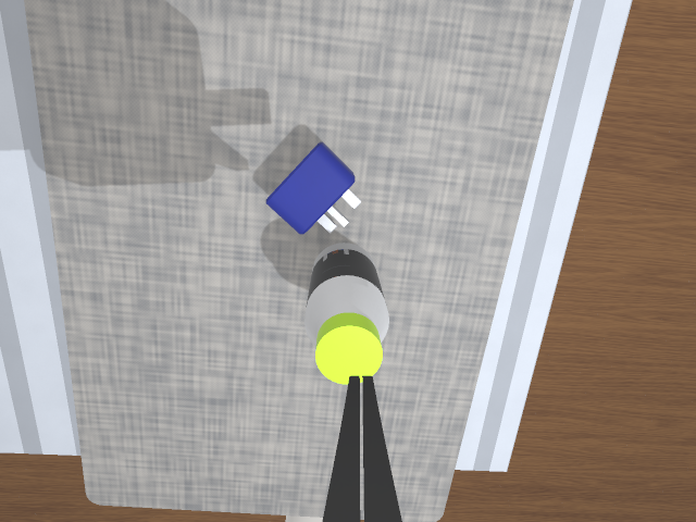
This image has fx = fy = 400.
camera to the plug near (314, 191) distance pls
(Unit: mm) about 219 mm
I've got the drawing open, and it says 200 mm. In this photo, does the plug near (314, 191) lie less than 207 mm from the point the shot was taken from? yes
